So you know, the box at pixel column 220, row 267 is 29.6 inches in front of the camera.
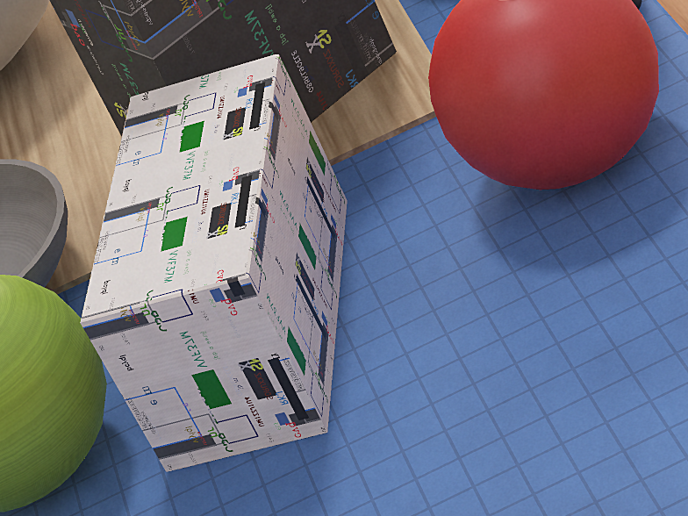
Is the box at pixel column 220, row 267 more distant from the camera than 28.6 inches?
yes
